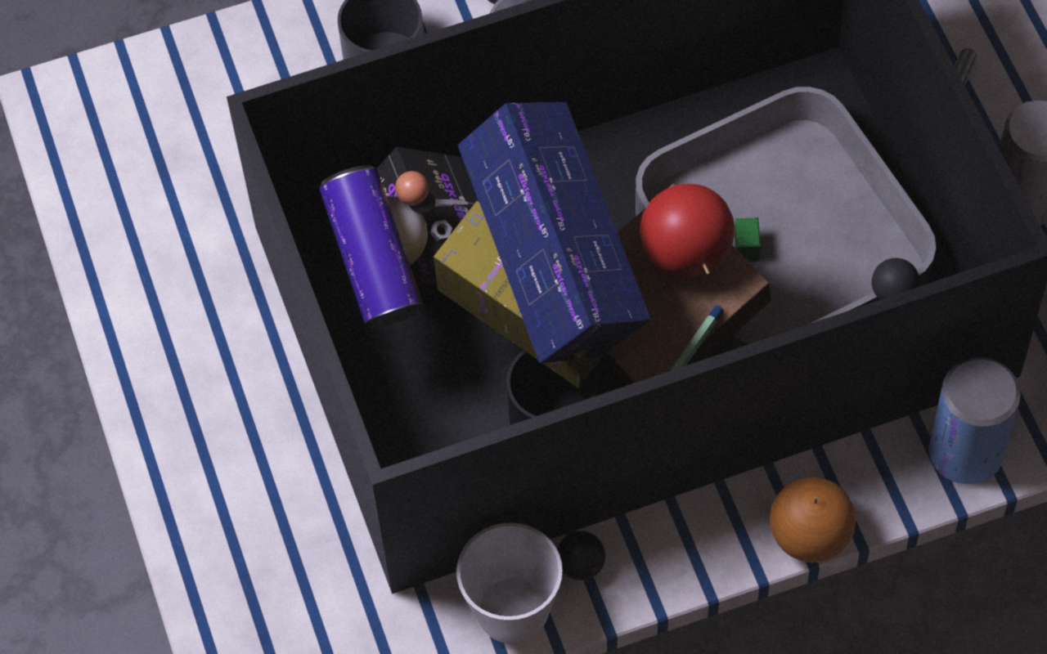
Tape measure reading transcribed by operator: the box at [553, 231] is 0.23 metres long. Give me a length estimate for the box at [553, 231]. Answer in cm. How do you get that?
Real span ≈ 23.0 cm (your figure)
There's nothing to calculate: the length is 23.0 cm.
